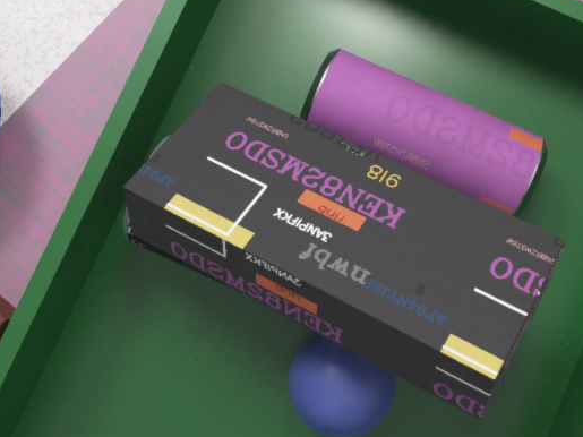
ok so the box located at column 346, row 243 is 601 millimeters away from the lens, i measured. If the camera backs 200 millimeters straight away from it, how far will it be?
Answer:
That comes to 801 millimeters.
